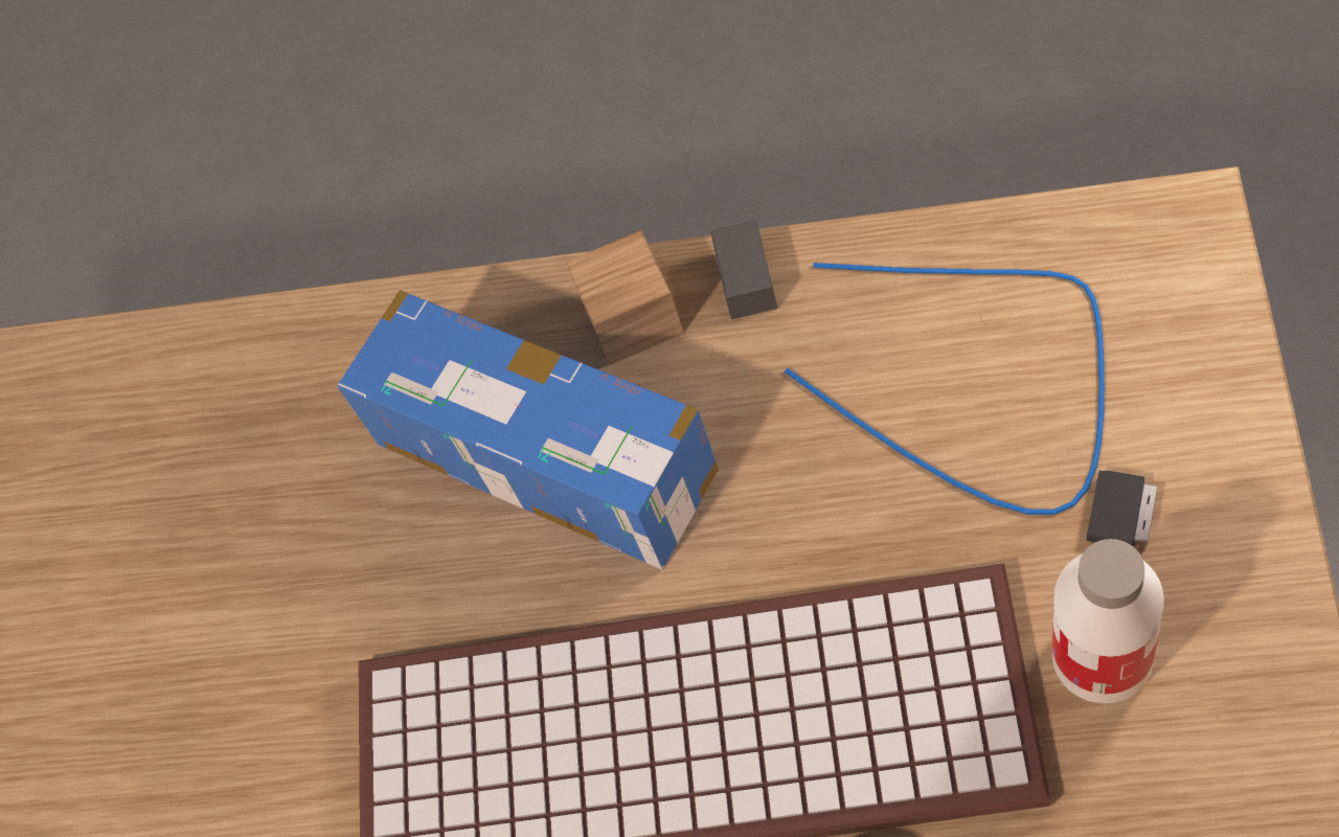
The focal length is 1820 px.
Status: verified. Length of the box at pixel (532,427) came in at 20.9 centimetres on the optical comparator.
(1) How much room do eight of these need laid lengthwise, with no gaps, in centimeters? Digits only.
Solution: 167.2
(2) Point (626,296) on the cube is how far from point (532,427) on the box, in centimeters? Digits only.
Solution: 10.8
